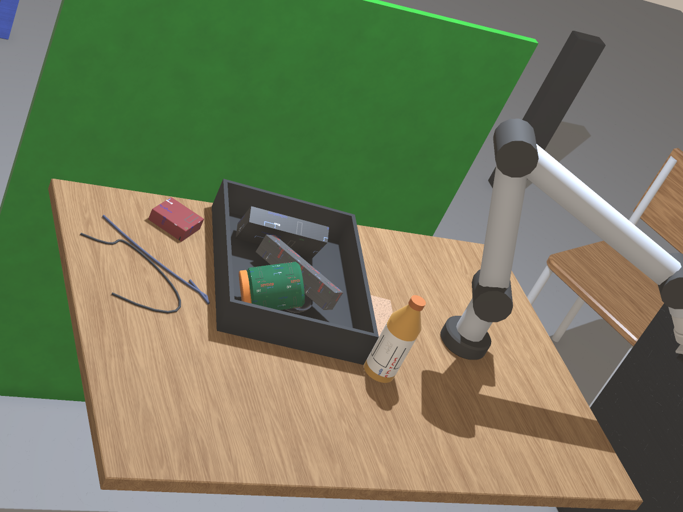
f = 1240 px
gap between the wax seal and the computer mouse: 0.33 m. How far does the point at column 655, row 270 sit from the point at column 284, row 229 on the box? 0.74 m
